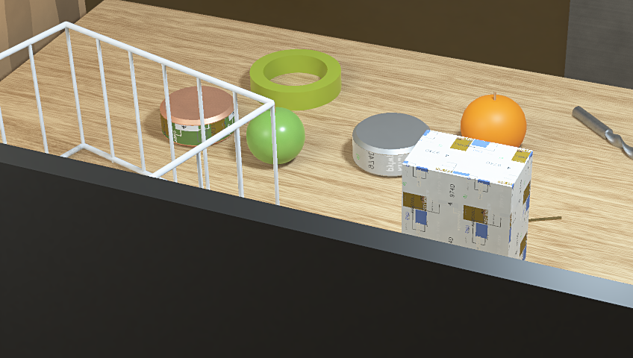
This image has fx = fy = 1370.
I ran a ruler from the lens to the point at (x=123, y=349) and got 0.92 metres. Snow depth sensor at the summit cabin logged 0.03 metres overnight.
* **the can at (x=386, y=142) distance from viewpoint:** 1.45 metres.
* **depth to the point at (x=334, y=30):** 3.42 metres.
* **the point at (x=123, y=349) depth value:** 0.92 metres.
